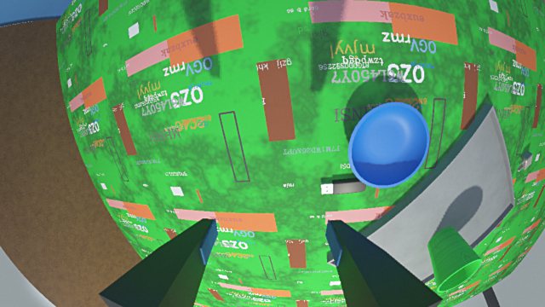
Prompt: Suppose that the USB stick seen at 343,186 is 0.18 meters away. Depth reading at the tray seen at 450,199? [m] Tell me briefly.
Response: 0.169 meters.

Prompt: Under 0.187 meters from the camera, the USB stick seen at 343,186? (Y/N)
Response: Y.

